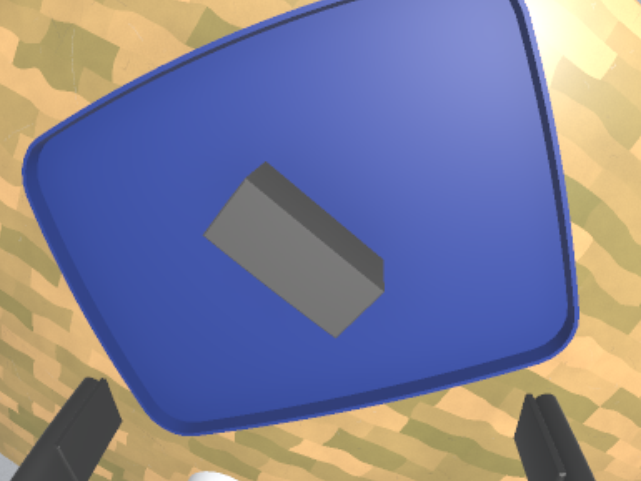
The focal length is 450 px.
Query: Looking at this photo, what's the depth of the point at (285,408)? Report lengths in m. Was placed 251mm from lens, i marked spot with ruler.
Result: It's 0.251 meters.
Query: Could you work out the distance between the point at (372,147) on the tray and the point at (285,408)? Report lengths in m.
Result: I get 0.158 meters.
